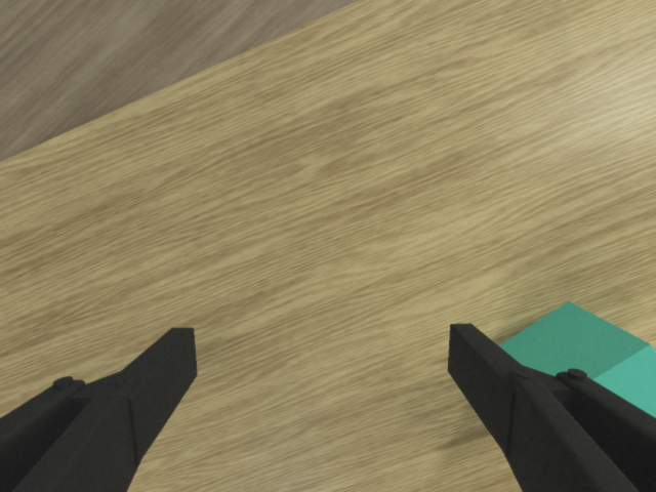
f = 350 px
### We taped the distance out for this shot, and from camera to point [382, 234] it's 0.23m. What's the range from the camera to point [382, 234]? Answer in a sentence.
Seen from the camera, point [382, 234] lies at a depth of 0.23m.

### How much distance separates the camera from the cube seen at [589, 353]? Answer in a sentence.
The cube seen at [589, 353] has a depth from the camera of 0.198m.

